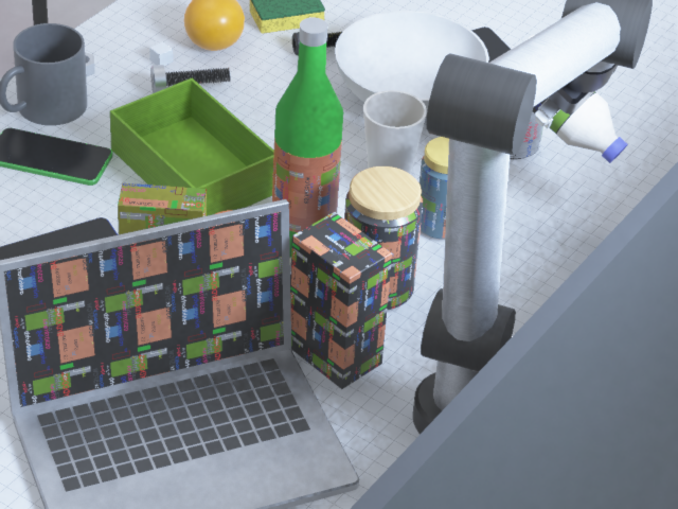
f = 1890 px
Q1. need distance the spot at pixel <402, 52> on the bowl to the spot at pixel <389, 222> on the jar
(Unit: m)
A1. around 0.5m

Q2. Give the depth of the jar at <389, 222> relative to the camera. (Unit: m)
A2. around 2.05m

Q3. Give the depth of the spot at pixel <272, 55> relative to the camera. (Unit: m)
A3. around 2.5m

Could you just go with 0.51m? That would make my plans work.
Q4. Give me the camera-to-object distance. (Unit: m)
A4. around 2.5m

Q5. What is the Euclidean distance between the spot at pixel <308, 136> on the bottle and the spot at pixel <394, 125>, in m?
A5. around 0.26m

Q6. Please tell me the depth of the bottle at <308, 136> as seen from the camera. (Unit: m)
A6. around 2.08m

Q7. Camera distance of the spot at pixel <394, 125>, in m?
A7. around 2.32m

